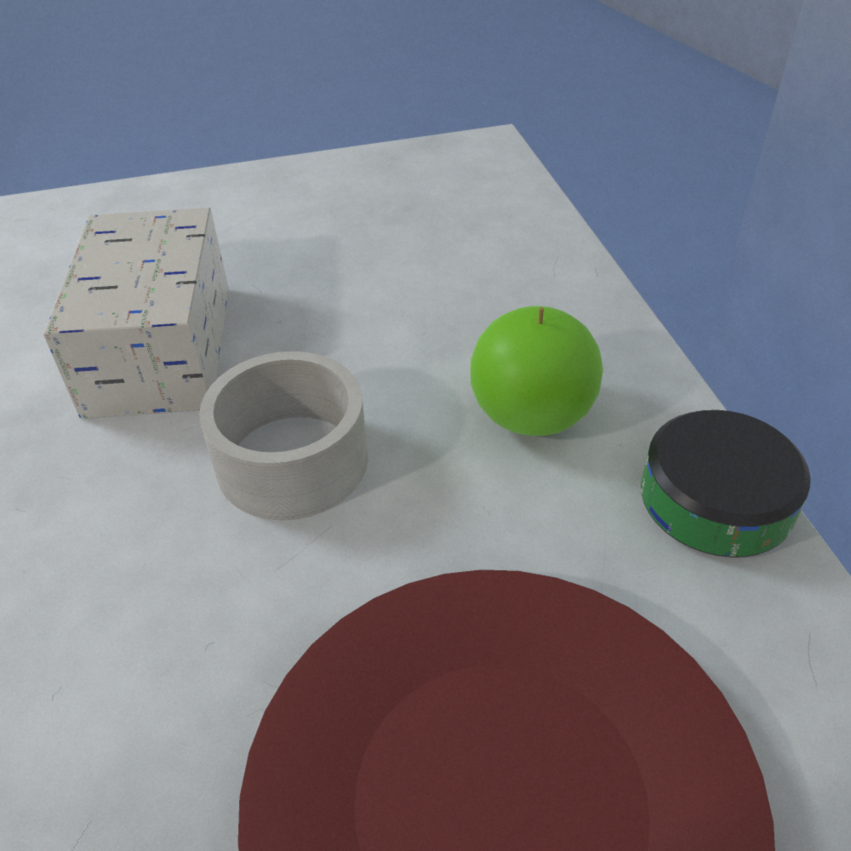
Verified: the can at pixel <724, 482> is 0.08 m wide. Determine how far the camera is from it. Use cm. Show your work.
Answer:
True span = 8.0 cm (your figure)
Edge pixels: (647, 457), (801, 509)
Apparent span = √((801 - 647)² + (509 - 457)²) = 163 px
Focal length ≈ 850 px
Depth = focal length · true span / apparent span = 850 · 8.0 / 163 = 41.7 cm
